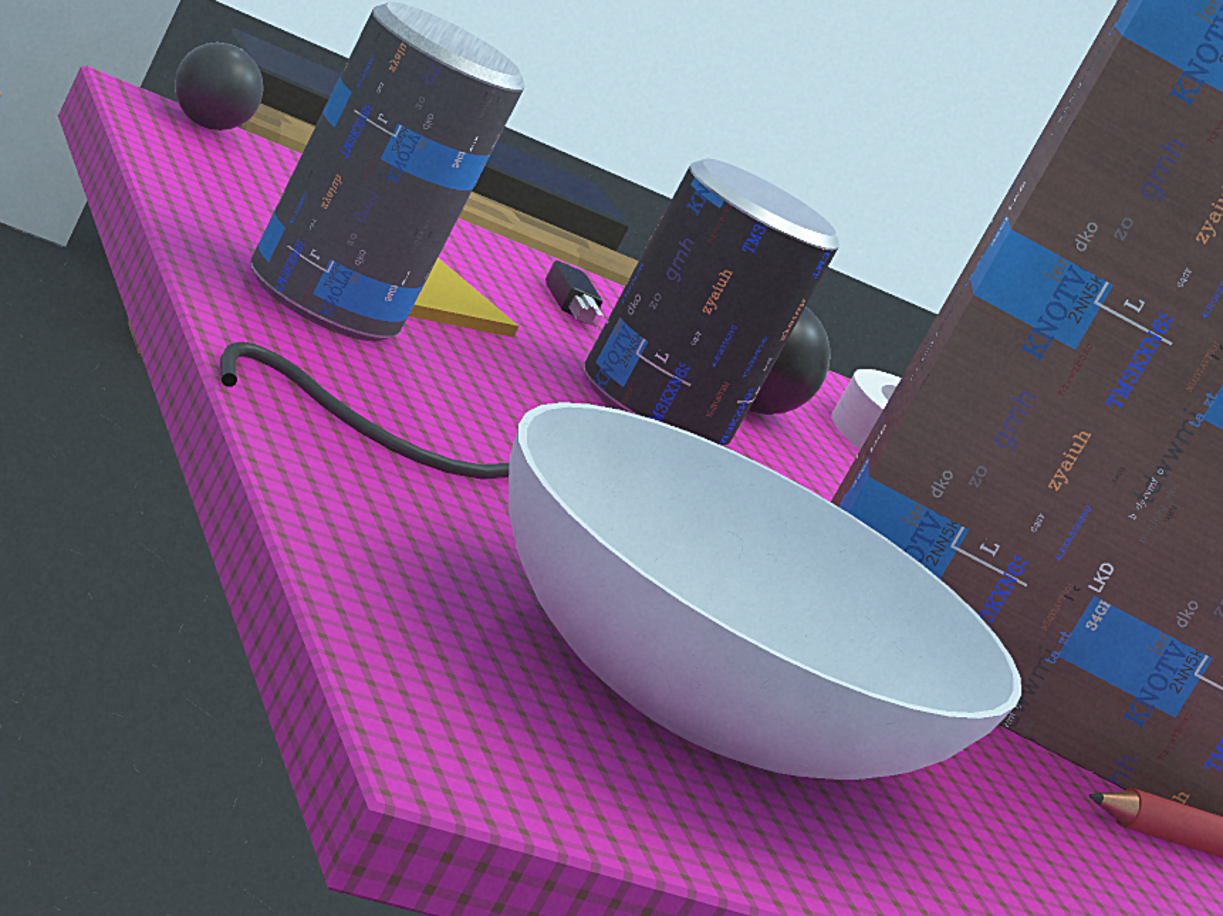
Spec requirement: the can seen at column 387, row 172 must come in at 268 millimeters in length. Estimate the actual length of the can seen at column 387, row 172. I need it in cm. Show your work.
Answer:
Distance from the camera ≈ 107.7 cm
Edges: (312, 321), (459, 27)
Size in the image = √((459 - 312)² + (321 - 27)²) = 329 px
Focal length ≈ 2730 px
True size = distance from the camera · size in the image / focal length = 107.7 · 329 / 2730 = 13.0 cm
